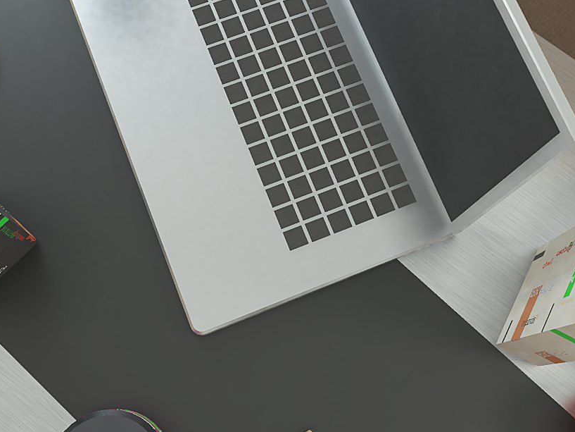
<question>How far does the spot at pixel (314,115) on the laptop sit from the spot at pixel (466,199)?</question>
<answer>14.8 centimeters.</answer>
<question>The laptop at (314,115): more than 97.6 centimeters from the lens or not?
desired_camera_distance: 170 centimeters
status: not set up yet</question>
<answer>Nope.</answer>
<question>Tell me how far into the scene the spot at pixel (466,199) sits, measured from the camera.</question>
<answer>55.9 centimeters.</answer>
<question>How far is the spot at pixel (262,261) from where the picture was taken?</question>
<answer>59.5 centimeters.</answer>
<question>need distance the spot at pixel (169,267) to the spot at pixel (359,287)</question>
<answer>15.1 centimeters.</answer>
